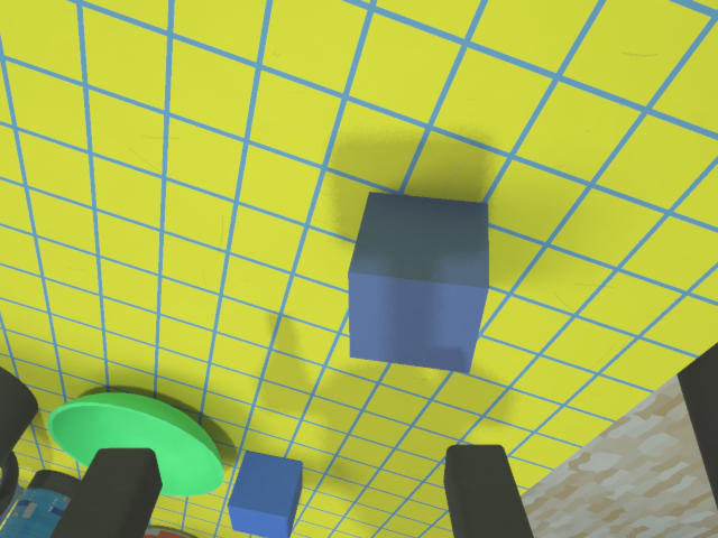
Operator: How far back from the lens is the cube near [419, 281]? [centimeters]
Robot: 16.5 cm
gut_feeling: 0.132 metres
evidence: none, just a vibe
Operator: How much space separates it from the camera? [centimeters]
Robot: 16.5 cm
